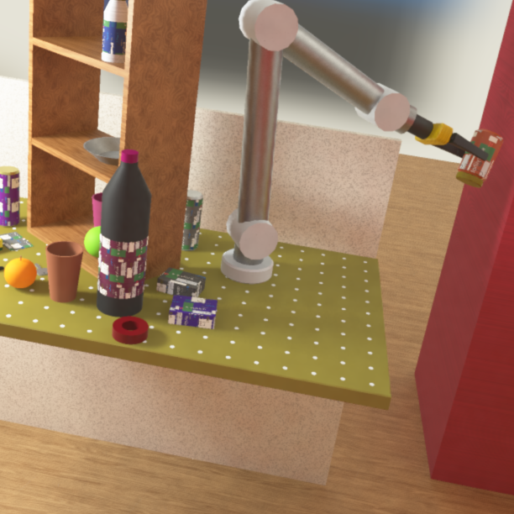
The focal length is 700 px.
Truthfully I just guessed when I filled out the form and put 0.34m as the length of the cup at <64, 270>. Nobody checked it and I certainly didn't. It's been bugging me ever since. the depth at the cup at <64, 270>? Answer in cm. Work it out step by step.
Physical size: about 11.6 cm
Edges: (64, 241), (64, 301)
Size in pixels = 301 - 241 = 60 px
Depth = focal length * physical size / size in pixels = 700 * 11.6 / 60 = 135.3 cm
